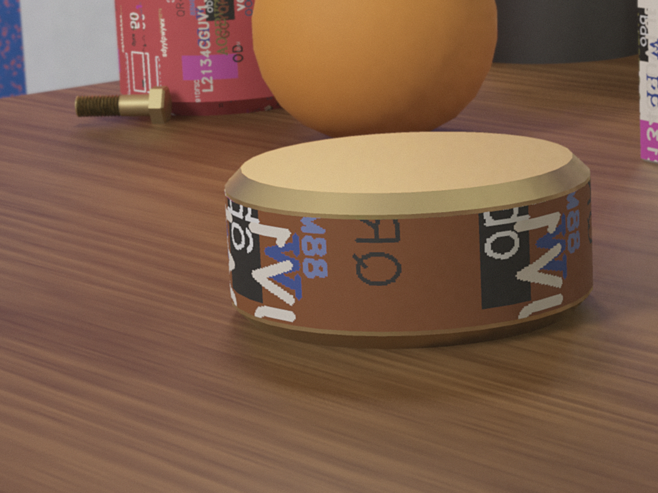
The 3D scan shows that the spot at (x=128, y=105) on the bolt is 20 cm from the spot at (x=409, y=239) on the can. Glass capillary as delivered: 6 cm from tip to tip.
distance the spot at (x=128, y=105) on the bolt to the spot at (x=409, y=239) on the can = 20 cm
